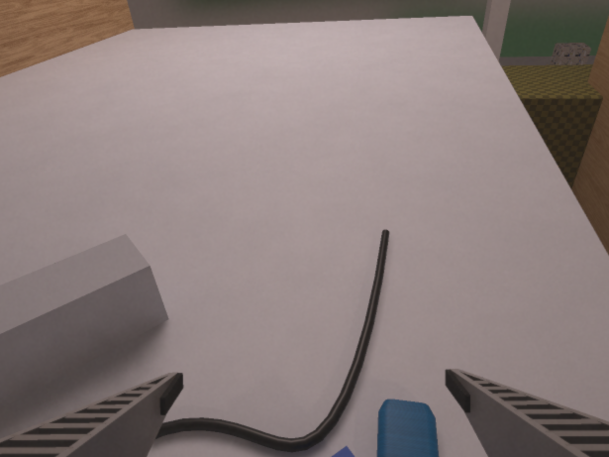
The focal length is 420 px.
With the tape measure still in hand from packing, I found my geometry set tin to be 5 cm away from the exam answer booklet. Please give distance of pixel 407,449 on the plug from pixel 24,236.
approx 39 cm
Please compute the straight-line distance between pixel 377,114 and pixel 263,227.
About 30 cm.
